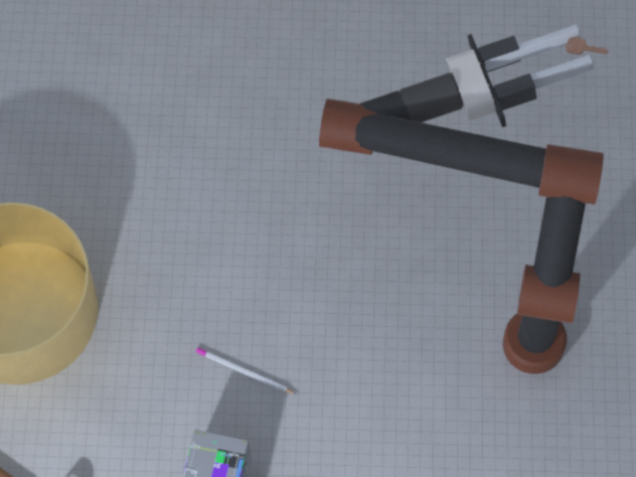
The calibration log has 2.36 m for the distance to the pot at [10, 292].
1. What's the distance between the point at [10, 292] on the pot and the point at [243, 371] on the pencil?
0.33 m
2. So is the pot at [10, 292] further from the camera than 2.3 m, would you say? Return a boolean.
true
